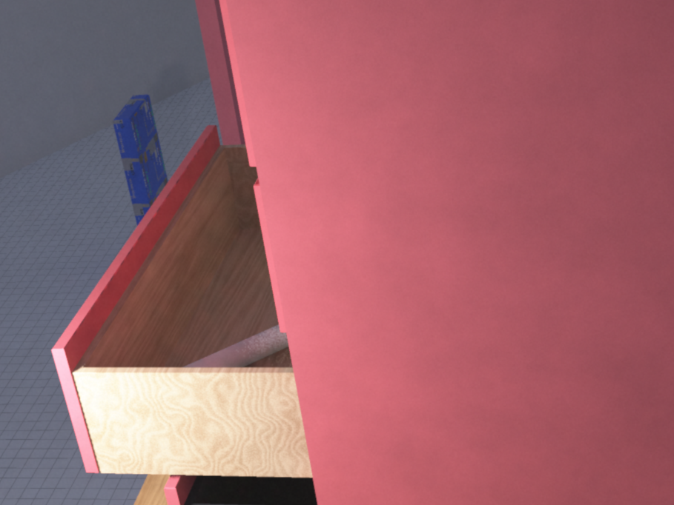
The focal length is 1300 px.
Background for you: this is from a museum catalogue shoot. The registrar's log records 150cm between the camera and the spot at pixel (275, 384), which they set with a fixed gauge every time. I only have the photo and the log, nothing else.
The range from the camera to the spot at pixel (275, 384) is 150cm.
